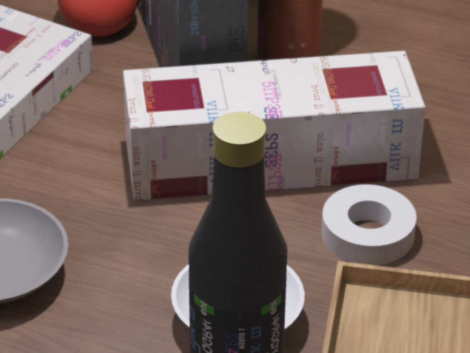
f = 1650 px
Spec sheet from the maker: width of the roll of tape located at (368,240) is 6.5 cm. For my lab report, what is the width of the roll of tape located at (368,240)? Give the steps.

Actual size = 6.5 cm (from the question)
There's nothing to calculate: the width is 6.5 cm.
